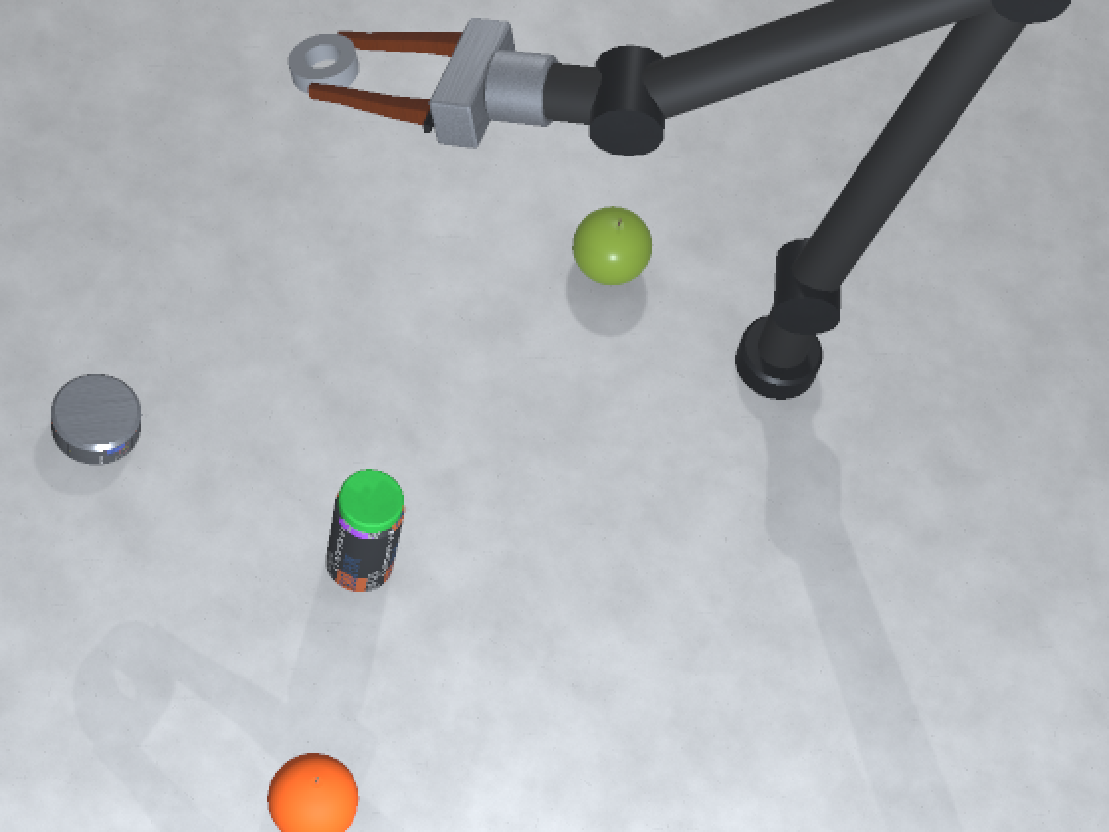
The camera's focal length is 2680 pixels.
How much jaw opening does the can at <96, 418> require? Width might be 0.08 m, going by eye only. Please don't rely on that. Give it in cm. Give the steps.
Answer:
Depth ≈ 254.9 cm
Endpoints: (52, 419), (139, 419)
Span in the image = 139 − 52 = 87 px
True span = depth × span in the image / focal length = 254.9 × 87 / 2680 = 8.3 cm
